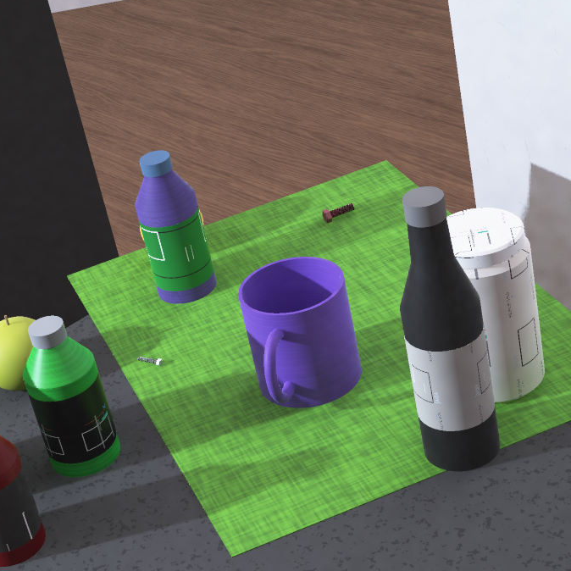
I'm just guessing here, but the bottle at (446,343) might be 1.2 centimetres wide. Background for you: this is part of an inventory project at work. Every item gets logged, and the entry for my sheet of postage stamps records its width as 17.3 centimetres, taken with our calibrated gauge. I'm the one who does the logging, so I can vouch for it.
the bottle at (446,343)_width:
5.9 centimetres
